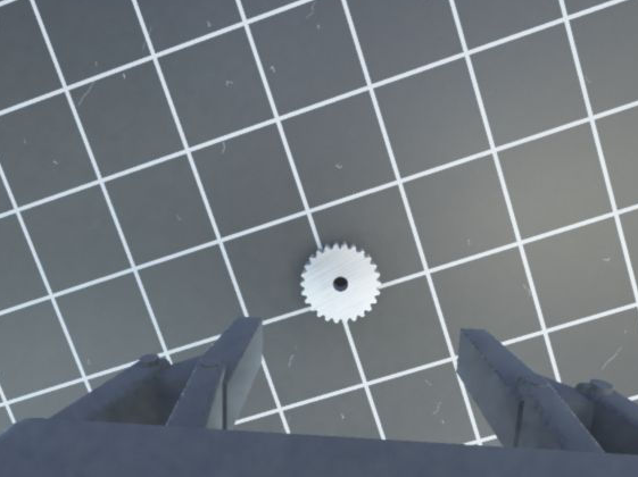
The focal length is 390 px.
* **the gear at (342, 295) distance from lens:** 0.21 meters
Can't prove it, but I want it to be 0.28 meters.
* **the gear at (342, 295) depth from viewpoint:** 0.21 meters
